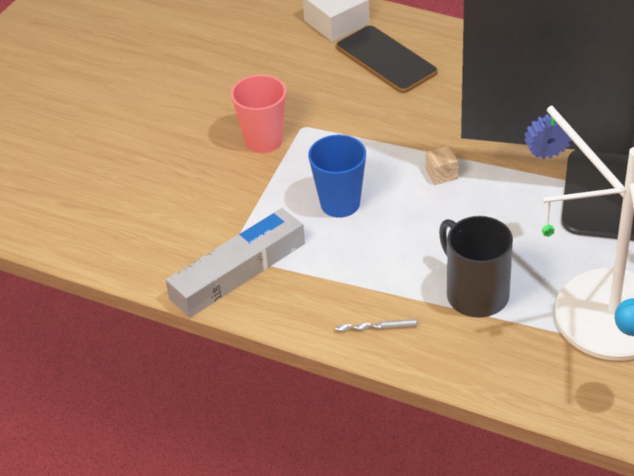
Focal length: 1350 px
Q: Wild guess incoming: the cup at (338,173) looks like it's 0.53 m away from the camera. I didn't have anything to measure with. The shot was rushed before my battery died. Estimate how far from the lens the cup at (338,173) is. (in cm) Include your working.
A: Physical span: about 6.5 cm
Opposite edges: (313, 176), (363, 176)
Span in pixels = 363 - 313 = 50 px
Depth = focal length * physical span / span in pixels = 1350 * 6.5 / 50 = 175.5 cm
